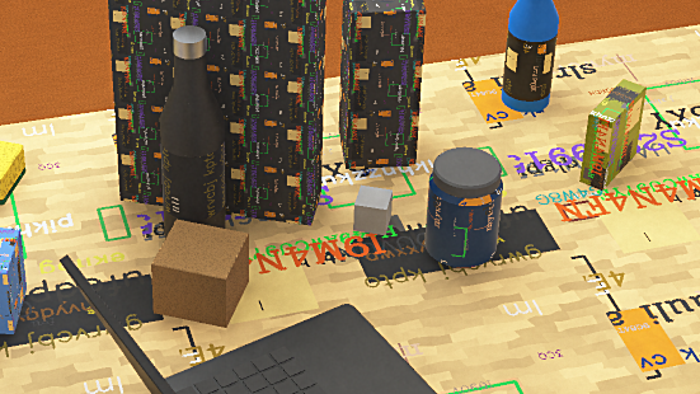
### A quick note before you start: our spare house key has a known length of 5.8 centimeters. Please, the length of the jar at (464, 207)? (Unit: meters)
0.12m

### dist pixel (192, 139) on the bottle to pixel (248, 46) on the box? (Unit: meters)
0.1m

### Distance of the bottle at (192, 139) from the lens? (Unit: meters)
1.54m

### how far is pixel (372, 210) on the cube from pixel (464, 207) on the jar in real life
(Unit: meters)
0.11m

